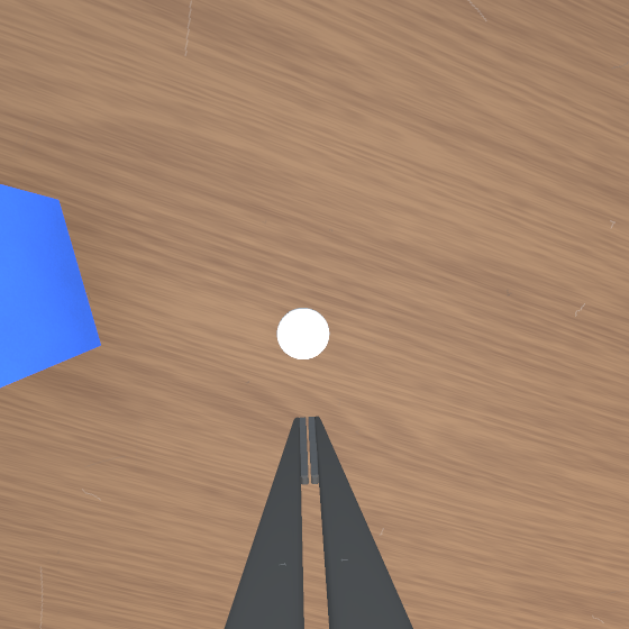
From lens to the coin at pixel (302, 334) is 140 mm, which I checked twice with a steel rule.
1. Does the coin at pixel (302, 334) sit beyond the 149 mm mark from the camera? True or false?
false
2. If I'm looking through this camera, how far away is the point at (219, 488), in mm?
The depth is 151 mm.
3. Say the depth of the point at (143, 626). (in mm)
The camera is 161 mm from the point at (143, 626).
